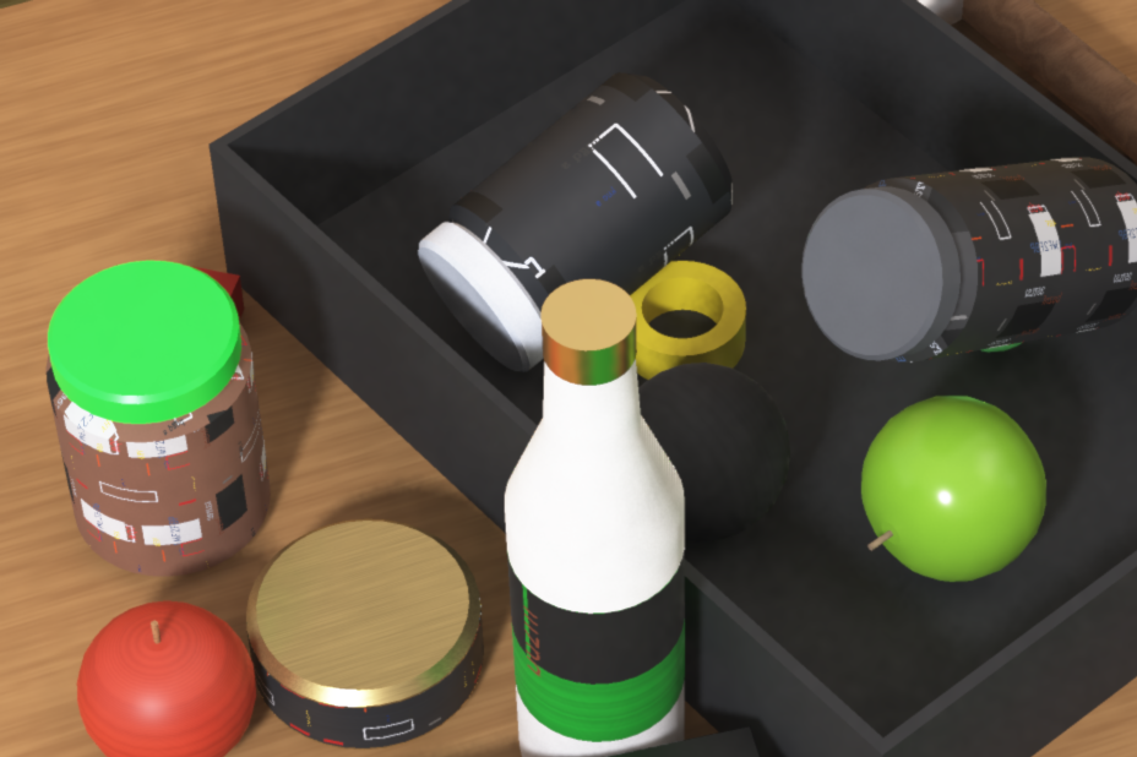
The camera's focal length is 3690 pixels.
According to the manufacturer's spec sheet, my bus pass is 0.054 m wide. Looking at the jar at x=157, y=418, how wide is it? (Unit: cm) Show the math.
Depth ≈ 134.2 cm
Edge pixels: (57, 432), (257, 404)
Span in pixels = √((257 − 57)² + (432 − 404)²) = 202 px
True span = depth × span in pixels ÷ focal length = 134.2 × 202 ÷ 3690 = 7.3 cm
